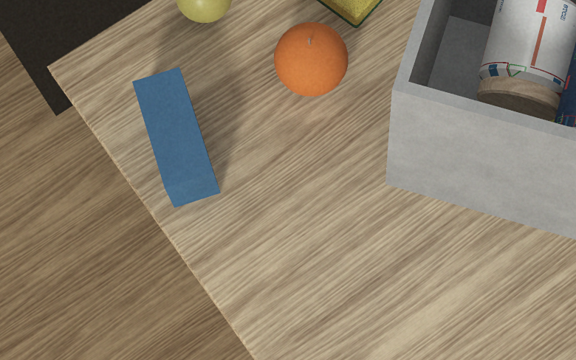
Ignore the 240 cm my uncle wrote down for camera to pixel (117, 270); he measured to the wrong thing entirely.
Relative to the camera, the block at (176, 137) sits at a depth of 102.8 cm.
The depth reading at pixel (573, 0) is 101.1 cm.
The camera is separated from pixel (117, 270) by 175.9 cm.
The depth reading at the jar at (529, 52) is 90.8 cm.
